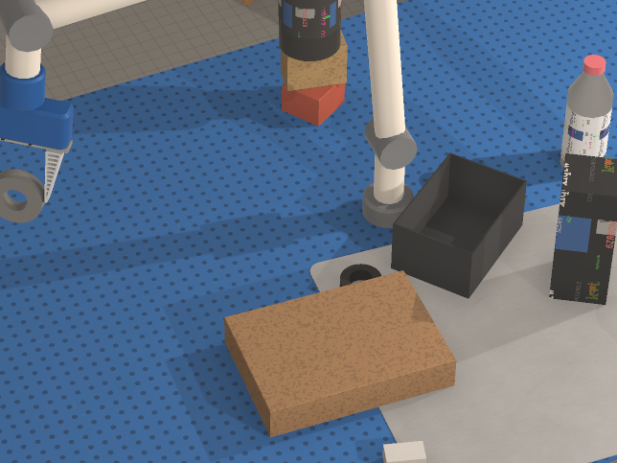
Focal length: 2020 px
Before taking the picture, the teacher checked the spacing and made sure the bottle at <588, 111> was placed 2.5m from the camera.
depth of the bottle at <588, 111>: 2.5m.
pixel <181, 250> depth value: 2.47m.
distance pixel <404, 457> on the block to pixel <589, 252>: 0.35m.
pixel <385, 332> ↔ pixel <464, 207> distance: 0.28m.
